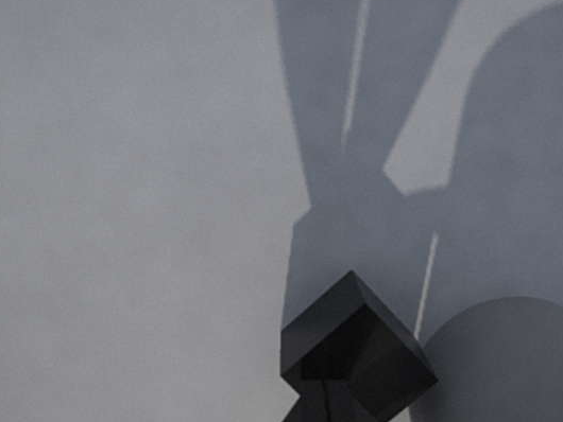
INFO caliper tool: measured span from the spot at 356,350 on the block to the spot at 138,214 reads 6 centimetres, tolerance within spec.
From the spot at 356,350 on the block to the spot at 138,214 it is 6 centimetres.
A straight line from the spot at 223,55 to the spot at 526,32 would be 6.9 centimetres long.
